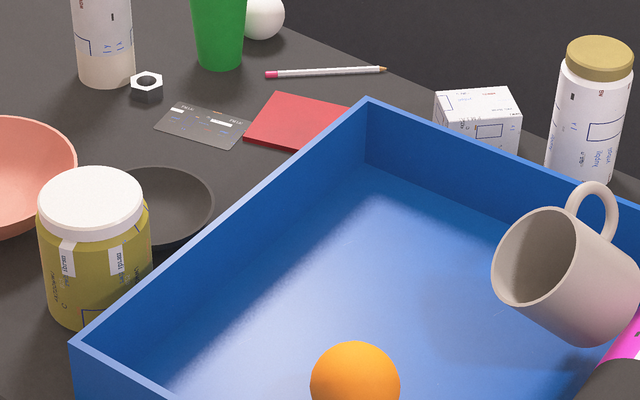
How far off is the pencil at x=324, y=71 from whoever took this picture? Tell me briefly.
Roughly 133 cm from the viewpoint.
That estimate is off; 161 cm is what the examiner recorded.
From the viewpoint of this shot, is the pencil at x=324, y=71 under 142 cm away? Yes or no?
No.
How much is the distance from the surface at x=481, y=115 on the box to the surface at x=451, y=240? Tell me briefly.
17 cm
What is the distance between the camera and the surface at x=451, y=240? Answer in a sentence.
The depth is 136 cm.
